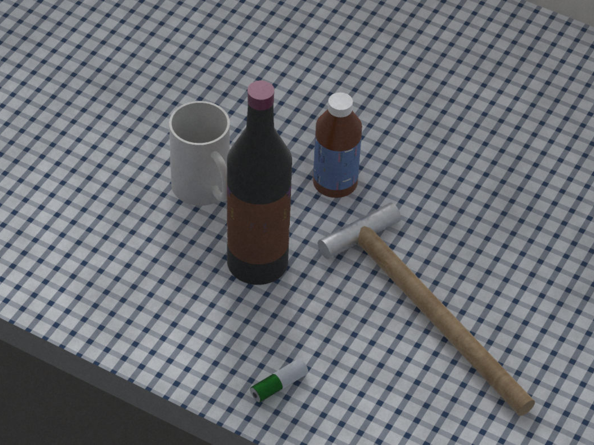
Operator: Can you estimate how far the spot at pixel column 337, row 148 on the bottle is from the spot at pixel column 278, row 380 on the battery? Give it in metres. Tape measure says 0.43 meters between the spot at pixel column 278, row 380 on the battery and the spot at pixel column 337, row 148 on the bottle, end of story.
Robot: 0.43 meters
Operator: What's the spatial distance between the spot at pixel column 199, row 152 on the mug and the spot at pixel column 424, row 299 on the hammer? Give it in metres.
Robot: about 0.44 meters
